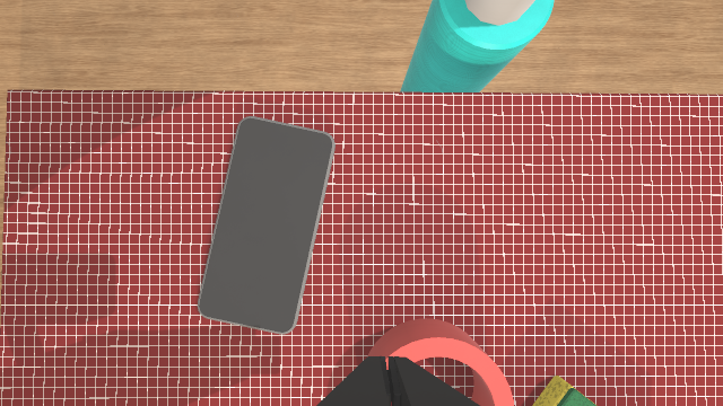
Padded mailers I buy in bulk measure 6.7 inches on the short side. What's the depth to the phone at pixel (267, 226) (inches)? 11.9
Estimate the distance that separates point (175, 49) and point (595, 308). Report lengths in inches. 40.6
